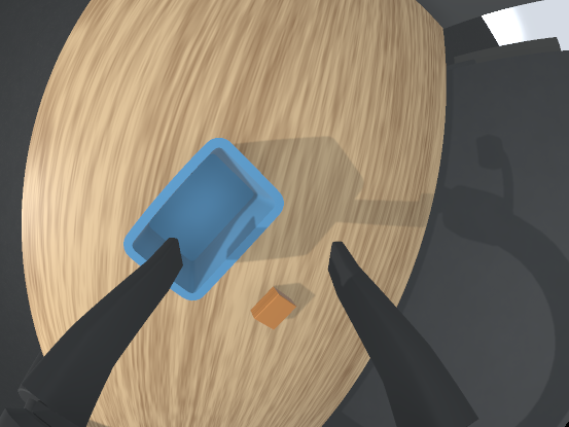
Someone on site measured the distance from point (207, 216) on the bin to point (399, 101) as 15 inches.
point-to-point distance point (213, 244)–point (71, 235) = 8 inches
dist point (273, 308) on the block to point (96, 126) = 13 inches
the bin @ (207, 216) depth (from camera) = 10 inches
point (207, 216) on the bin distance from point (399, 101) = 15 inches
